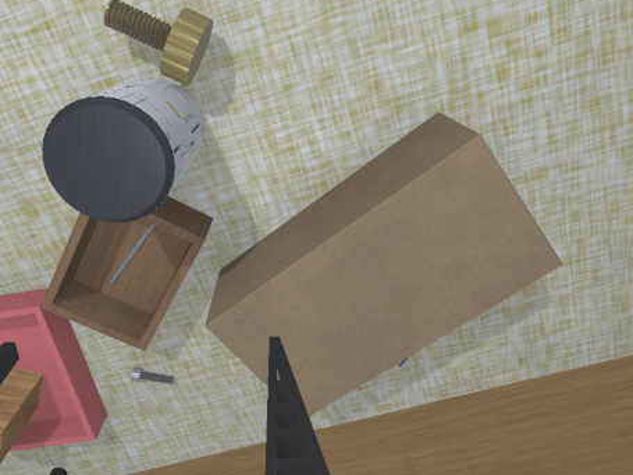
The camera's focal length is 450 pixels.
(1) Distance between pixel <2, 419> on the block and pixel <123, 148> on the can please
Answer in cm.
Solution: 29.4 cm.
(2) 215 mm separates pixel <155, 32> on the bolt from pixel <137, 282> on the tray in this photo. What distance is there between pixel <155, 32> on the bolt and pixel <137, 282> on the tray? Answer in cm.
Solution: 21.5 cm.
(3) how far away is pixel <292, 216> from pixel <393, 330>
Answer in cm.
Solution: 12.2 cm.
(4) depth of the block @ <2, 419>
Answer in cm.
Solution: 37.8 cm.
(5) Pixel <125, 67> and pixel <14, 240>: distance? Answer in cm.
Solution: 18.3 cm.
